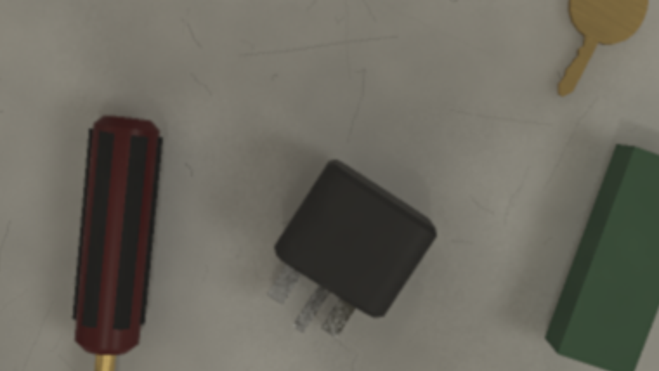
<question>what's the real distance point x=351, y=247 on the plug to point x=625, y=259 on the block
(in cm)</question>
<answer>Roughly 9.3 cm</answer>
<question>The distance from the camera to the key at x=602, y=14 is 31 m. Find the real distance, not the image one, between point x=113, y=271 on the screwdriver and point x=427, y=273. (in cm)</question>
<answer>Roughly 10.7 cm</answer>
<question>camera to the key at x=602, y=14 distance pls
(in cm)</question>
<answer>Roughly 31 cm. The 31 m figure must have the wrong number or unit.</answer>
